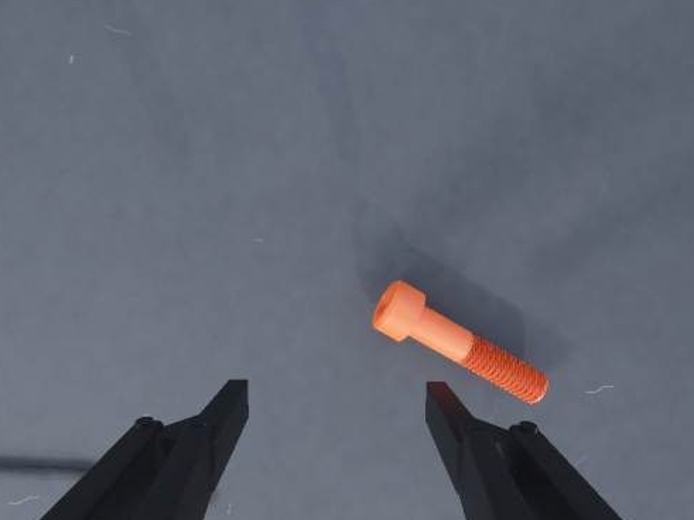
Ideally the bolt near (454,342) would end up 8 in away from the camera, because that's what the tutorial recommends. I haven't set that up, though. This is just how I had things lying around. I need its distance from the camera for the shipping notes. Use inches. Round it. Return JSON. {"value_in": 7}
